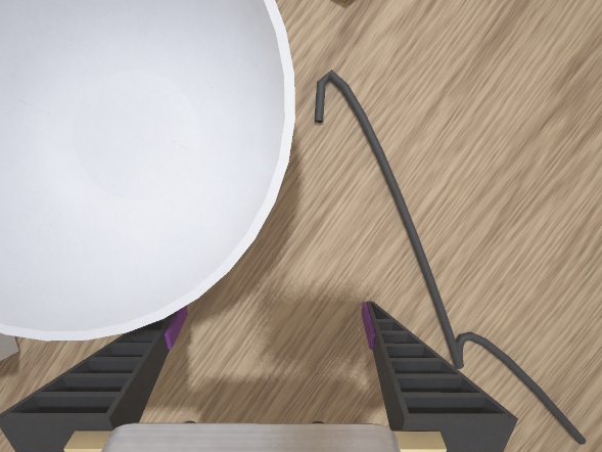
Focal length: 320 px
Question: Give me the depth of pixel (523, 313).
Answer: 15.4 cm.

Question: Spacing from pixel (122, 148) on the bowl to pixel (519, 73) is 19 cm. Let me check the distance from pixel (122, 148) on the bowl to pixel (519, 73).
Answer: 19 cm.

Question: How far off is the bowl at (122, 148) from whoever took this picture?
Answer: 15.2 cm.

